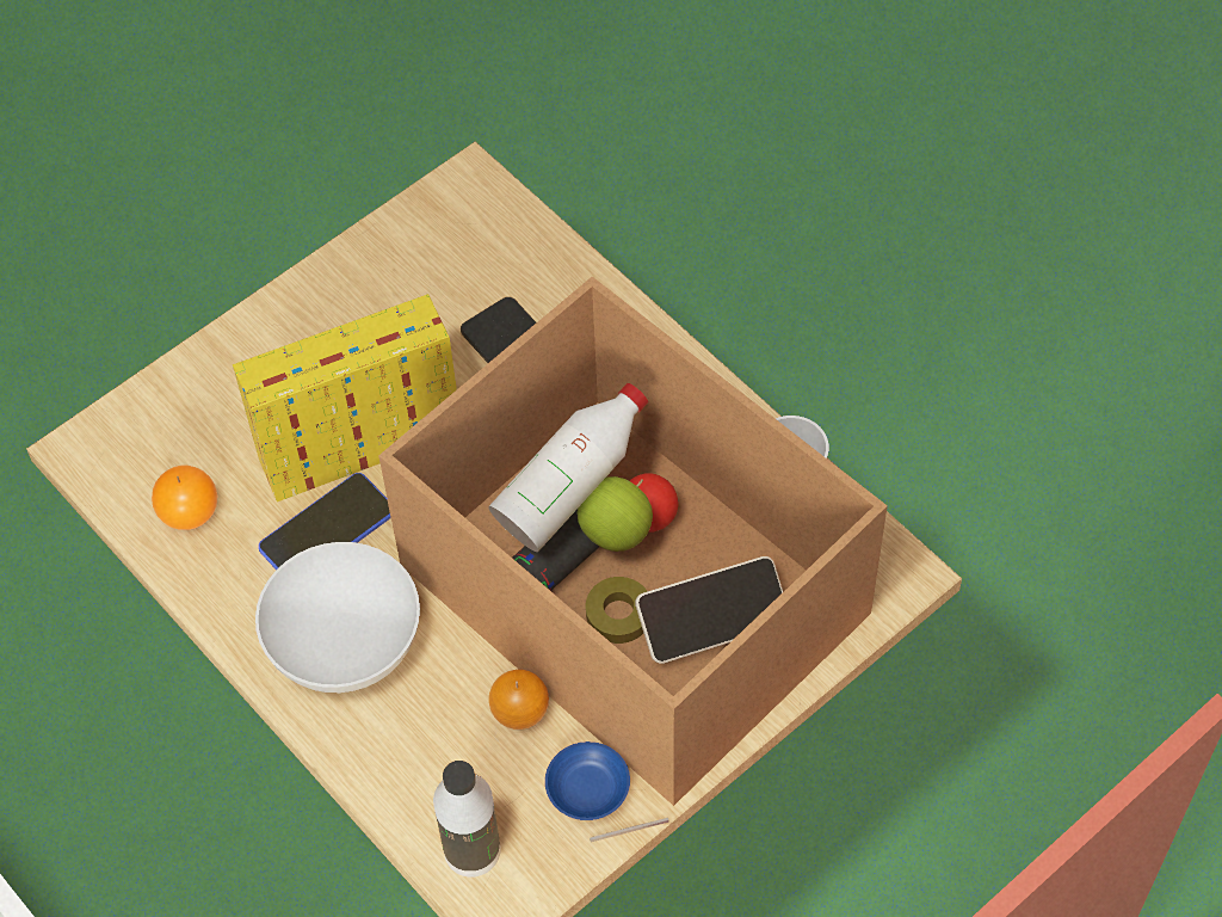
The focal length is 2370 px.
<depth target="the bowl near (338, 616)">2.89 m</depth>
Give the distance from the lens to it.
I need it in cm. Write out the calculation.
Distance ≈ 289.0 cm (from the question)
So the depth is 289.0 cm.
